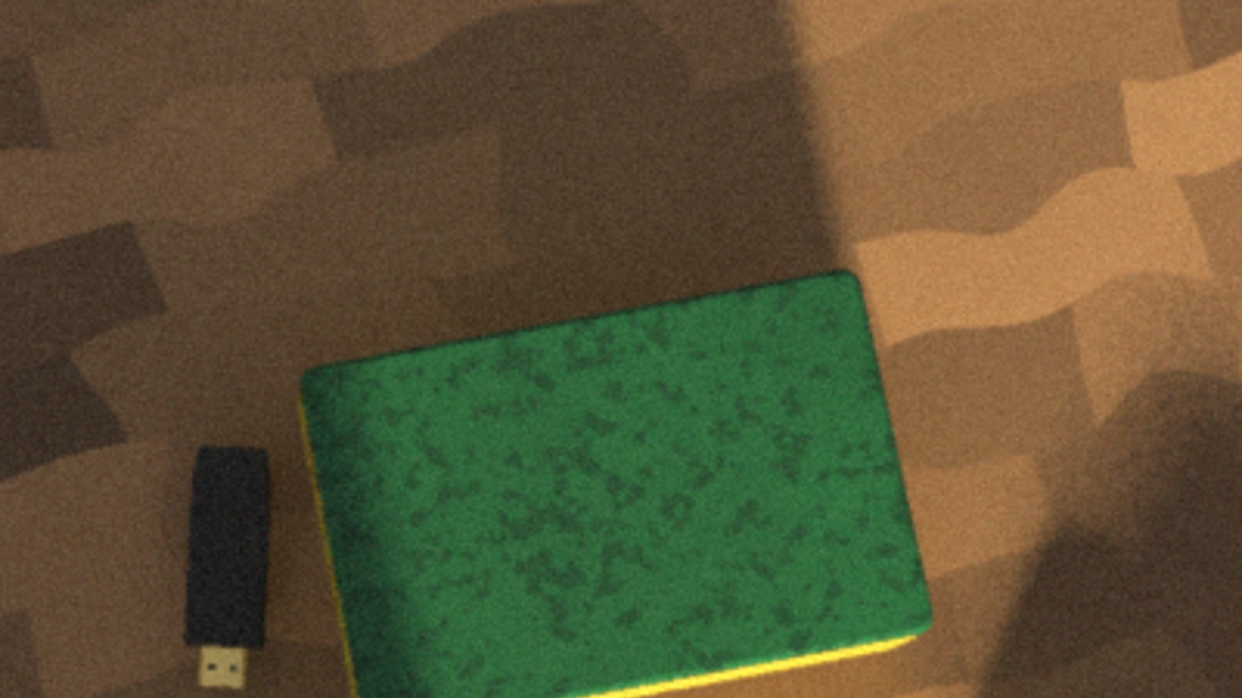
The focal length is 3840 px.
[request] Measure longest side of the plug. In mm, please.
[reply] 41 mm
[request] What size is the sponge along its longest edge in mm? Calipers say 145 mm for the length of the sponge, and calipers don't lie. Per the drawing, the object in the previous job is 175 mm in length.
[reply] 145 mm
